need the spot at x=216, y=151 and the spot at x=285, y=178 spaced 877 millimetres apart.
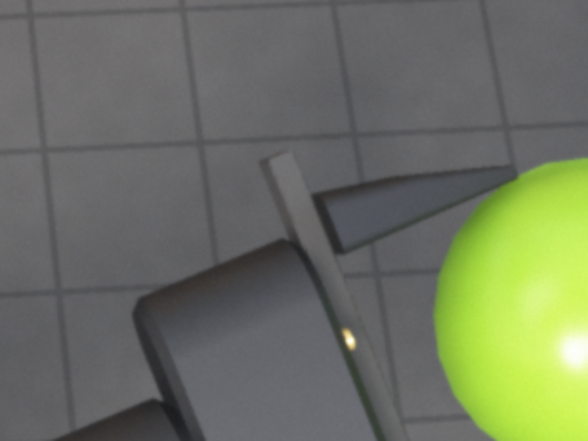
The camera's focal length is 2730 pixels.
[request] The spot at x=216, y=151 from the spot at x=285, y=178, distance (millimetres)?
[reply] ~186 millimetres
